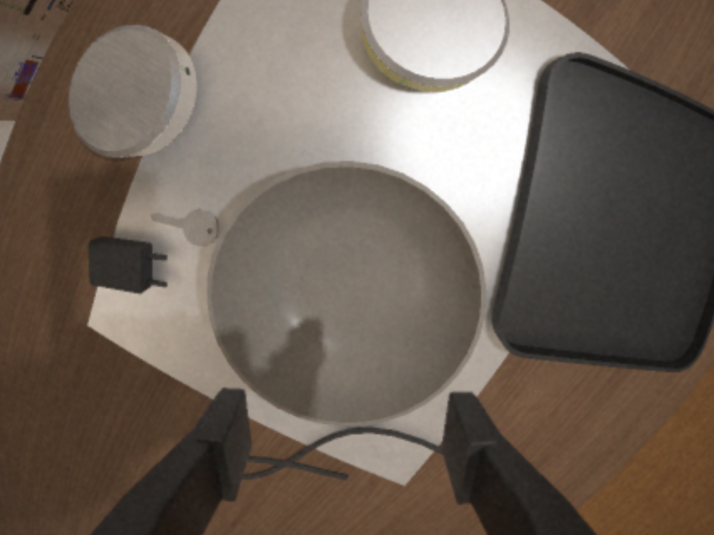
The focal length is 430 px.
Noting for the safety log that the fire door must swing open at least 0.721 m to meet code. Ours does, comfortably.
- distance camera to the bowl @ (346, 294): 0.281 m
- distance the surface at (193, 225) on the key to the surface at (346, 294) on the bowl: 0.112 m
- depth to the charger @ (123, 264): 0.261 m
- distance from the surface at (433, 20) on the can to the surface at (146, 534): 0.248 m
